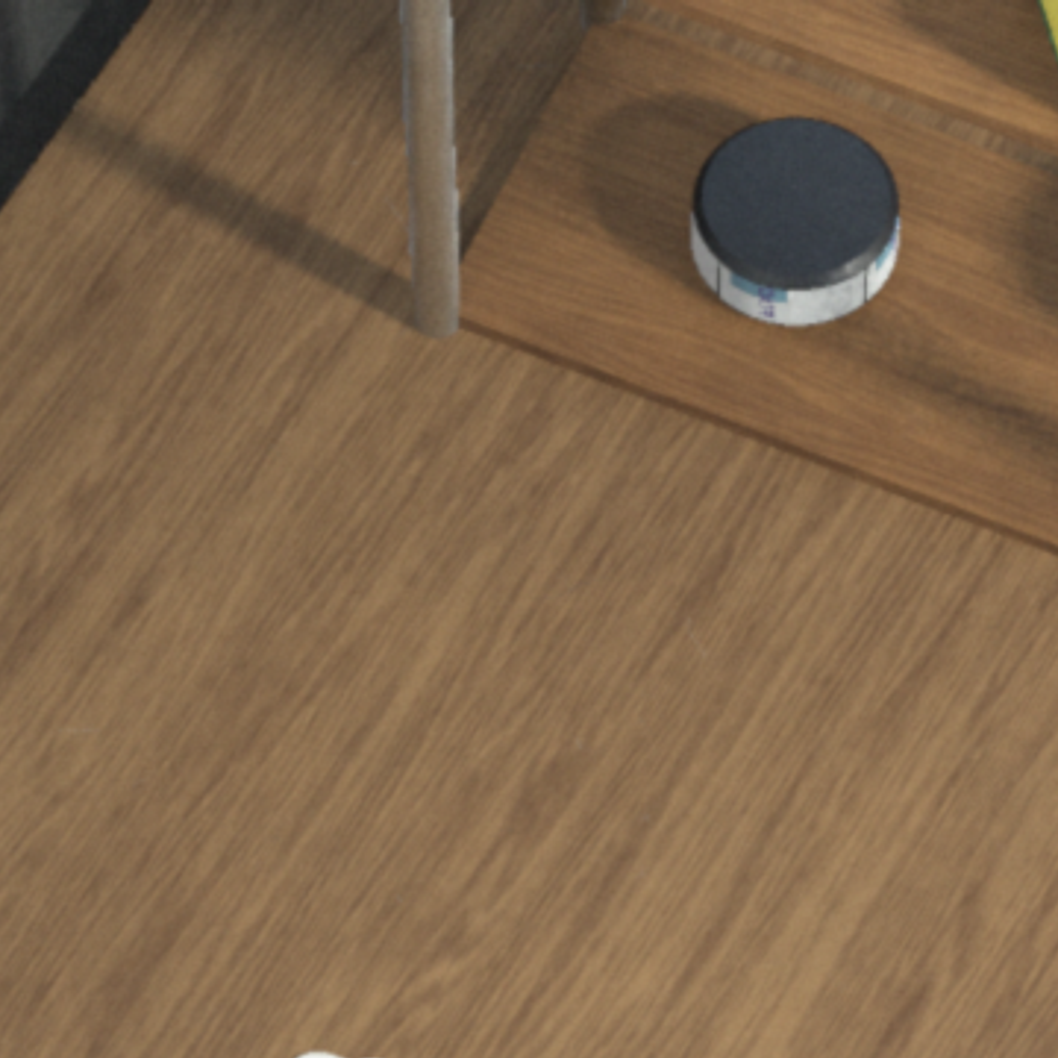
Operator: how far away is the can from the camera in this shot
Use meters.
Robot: 3 m
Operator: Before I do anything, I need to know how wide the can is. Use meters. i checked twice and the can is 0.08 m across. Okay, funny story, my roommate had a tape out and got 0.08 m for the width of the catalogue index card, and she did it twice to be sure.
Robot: 0.08 m
